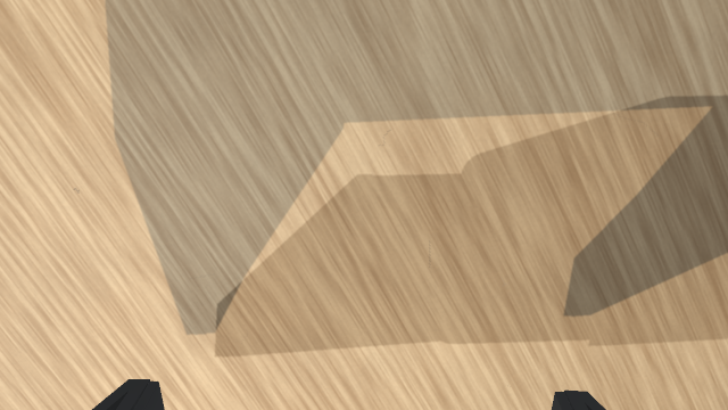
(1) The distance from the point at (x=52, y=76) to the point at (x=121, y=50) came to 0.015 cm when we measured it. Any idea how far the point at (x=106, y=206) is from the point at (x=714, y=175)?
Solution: Approximately 0.136 m
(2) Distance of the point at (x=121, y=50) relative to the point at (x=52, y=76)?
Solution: Roughly 0.015 m. The 0.015 cm figure must have the wrong number or unit.
